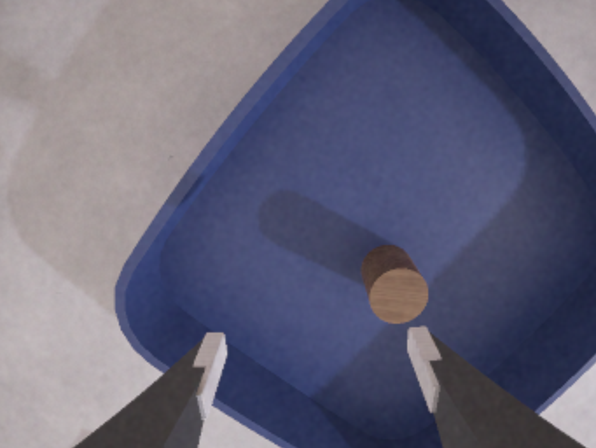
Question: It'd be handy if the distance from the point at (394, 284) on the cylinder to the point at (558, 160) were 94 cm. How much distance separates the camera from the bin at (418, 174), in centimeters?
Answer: Roughly 20.7 cm

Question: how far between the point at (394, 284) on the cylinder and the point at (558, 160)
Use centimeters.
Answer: Roughly 11.8 cm

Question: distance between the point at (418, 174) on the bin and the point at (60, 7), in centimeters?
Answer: Roughly 21.1 cm

